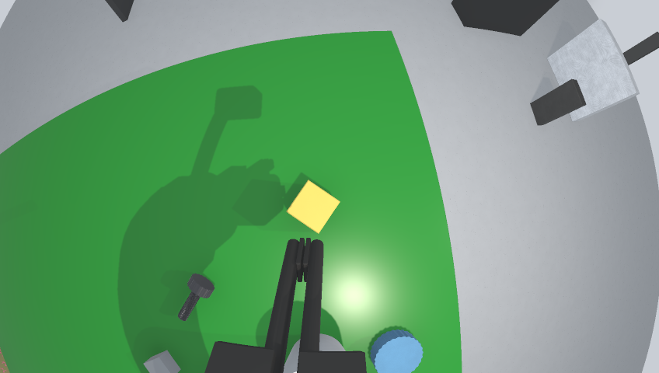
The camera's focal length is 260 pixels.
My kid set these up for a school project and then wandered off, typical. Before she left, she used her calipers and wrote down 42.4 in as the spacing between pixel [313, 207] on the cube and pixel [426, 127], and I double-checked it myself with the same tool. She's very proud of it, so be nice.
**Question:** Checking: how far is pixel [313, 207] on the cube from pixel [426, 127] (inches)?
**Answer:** 42.4

